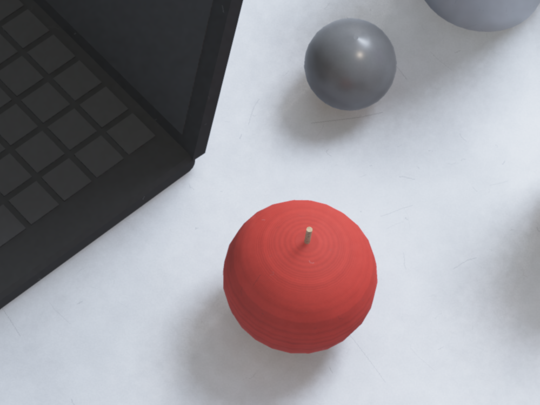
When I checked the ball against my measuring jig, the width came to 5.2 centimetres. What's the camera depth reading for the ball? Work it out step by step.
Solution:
Actual span = 5.2 cm, as given
Endpoints: (309, 84), (391, 43)
Span in pixels = sqrt((391 - 309)**2 + (84 - 43)**2) = 92 px
Focal length ~ 2030 px
Distance = focal length * actual span / span in pixels = 2030 * 5.2 / 92 = 114.7 cm
